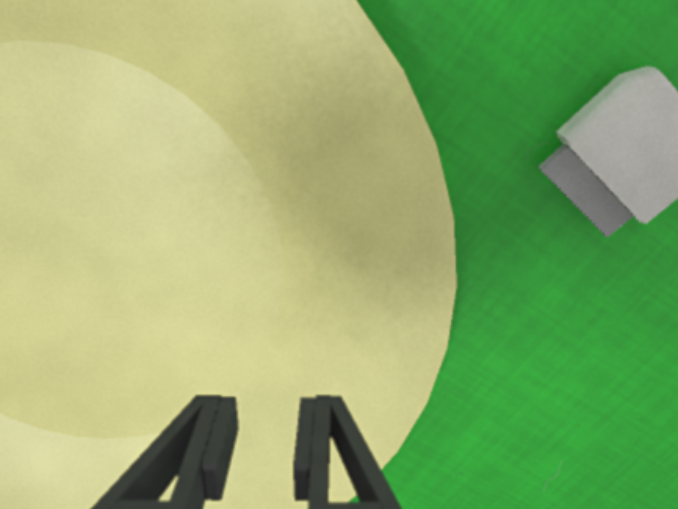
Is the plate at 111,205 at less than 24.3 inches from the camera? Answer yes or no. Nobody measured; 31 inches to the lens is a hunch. Yes.
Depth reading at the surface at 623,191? 6.3 inches.
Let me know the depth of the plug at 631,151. 6.1 inches.
